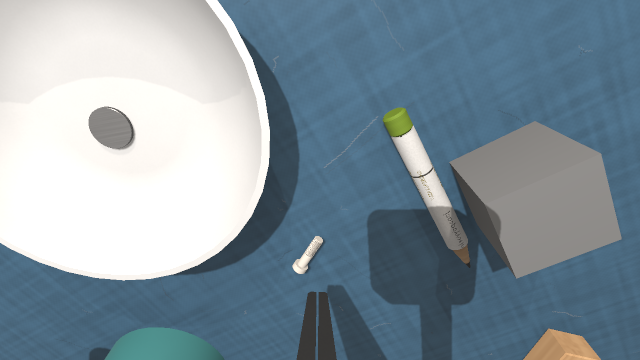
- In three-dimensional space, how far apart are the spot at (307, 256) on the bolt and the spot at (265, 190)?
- 4.1 cm
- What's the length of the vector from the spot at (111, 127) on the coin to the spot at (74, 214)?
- 4.7 cm
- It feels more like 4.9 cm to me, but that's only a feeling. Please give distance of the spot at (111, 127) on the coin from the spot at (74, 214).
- 4.7 cm
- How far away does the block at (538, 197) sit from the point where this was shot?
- 12 cm
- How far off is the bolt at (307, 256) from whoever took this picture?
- 17.5 cm
